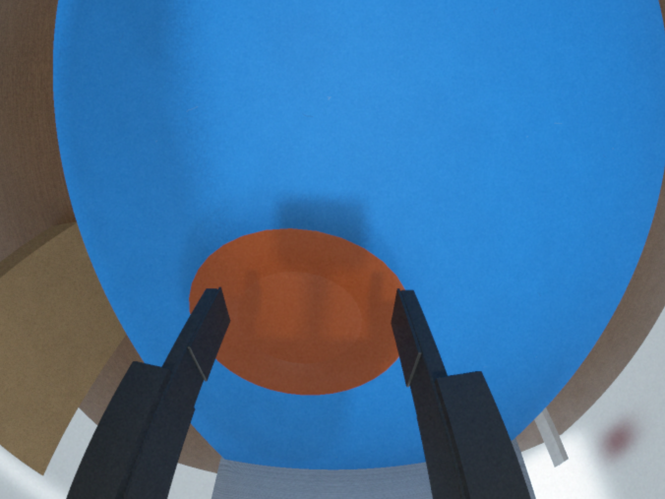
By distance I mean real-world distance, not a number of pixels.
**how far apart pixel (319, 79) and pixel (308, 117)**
Approx. 0.03 m

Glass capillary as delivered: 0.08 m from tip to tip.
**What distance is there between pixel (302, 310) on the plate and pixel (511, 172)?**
Approx. 0.229 m

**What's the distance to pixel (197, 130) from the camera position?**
Approx. 0.177 m

